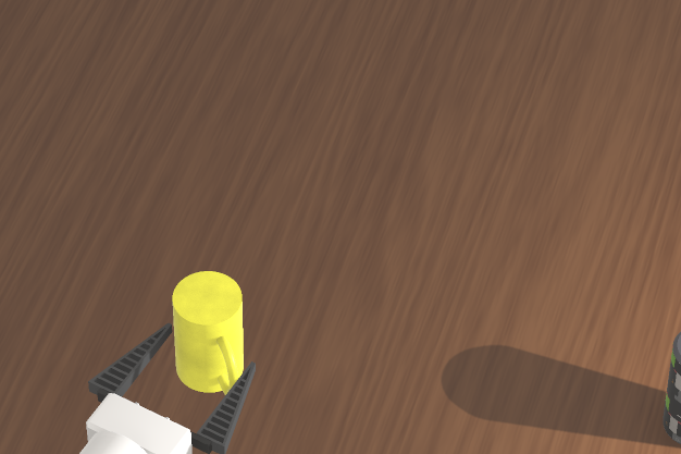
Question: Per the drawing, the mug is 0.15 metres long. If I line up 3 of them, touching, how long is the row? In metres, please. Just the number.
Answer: 0.45

